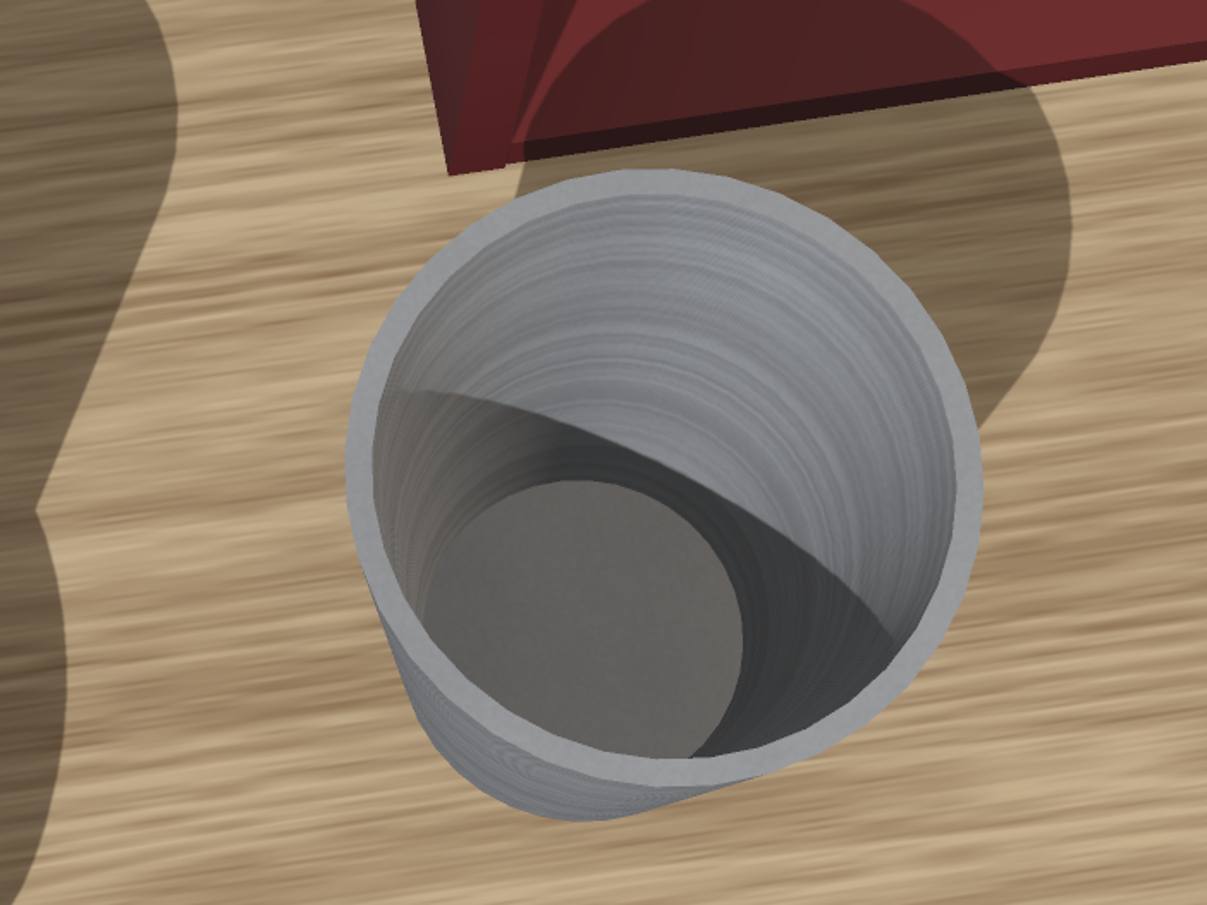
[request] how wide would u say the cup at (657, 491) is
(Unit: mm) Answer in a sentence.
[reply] In reality, the cup at (657, 491) is 70 millimetres wide.
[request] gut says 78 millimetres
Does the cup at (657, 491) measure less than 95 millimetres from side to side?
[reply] Yes.
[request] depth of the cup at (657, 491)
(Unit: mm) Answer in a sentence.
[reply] Along the camera's viewing axis, the cup at (657, 491) is 435 millimetres out.
